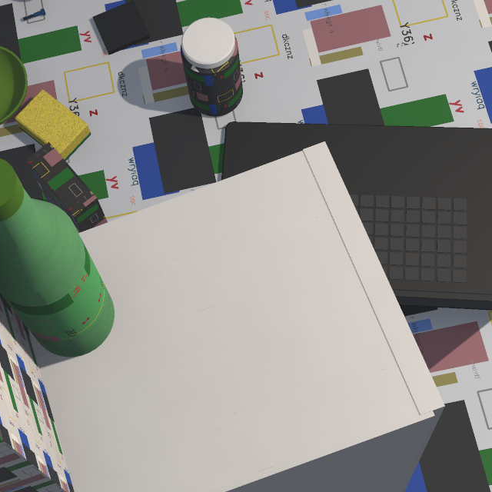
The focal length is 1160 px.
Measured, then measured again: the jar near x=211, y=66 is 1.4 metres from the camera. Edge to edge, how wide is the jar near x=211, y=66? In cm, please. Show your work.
Distance from the camera = 140.0 cm, as given
Opposite edges: (184, 70), (239, 63)
Size in pixels = sqrt((239 - 184)^2 + (70 - 63)^2) = 55 px
True size = distance from the camera * size in pixels / focal length = 140.0 * 55 / 1160 = 6.6 cm
